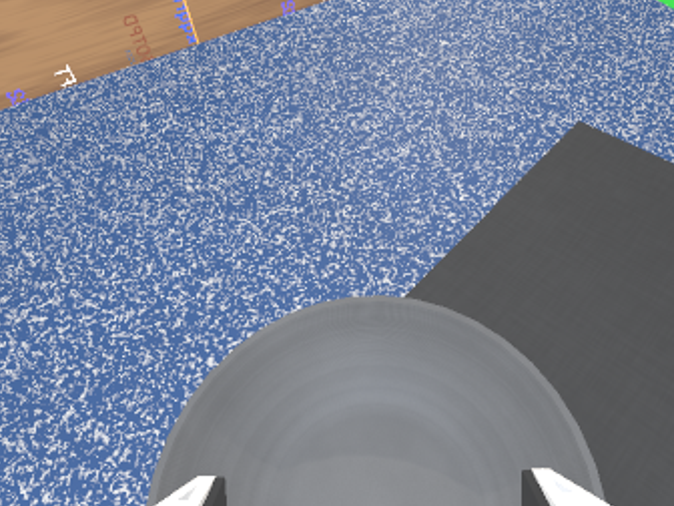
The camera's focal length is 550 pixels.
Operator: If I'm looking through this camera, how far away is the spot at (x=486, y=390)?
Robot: 230mm
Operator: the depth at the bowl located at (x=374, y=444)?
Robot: 238mm
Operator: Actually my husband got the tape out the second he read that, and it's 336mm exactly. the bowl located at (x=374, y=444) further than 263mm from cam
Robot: yes
